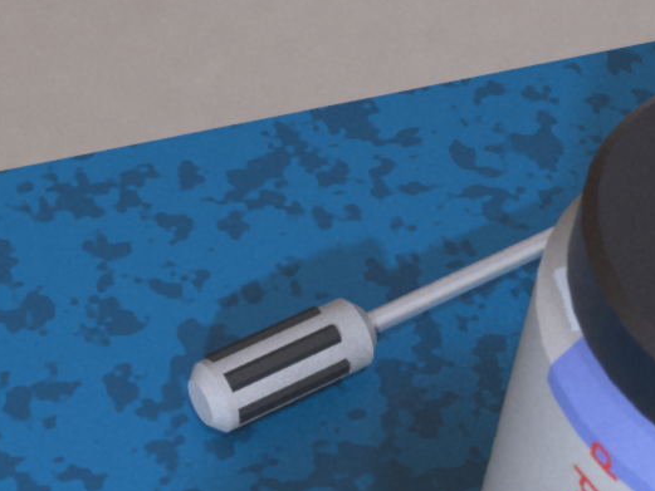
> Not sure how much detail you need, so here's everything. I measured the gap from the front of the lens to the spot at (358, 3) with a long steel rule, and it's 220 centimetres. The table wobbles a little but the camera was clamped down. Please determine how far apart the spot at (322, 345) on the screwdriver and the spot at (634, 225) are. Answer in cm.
17.7 centimetres
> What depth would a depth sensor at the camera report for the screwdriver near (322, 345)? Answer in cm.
44.6 centimetres
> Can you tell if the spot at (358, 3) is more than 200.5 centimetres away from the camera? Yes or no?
yes
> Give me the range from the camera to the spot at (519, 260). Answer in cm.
48.3 centimetres
